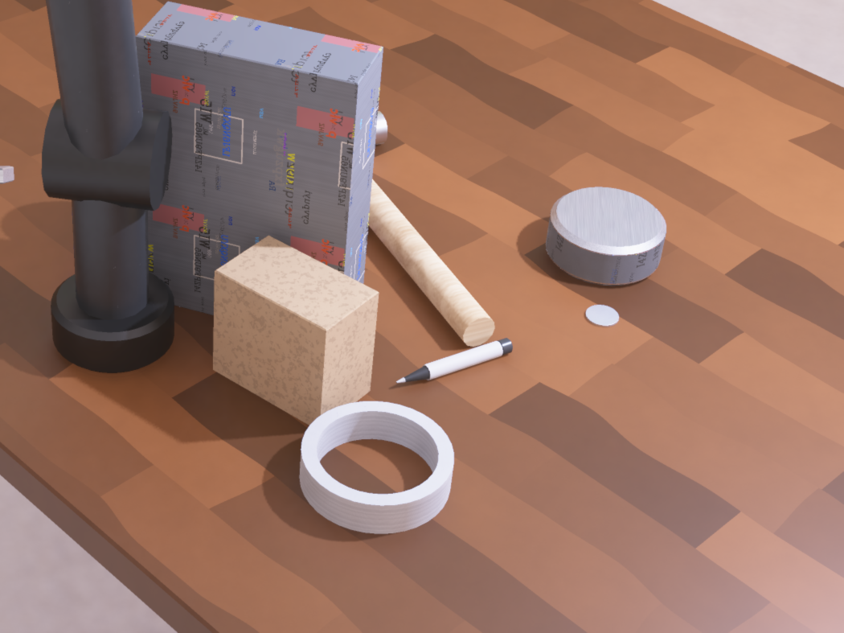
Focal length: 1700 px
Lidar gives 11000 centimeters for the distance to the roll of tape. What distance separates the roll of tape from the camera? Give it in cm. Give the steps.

11000 centimeters can't be right, so I'll go by the picture.
Actual size ≈ 9.3 cm
Endpoints: (300, 459), (452, 475)
Size in the image = √((452 - 300)² + (475 - 459)²) = 153 px
Depth = focal length × actual size / size in the image = 1700 × 9.3 / 153 = 103.3 cm
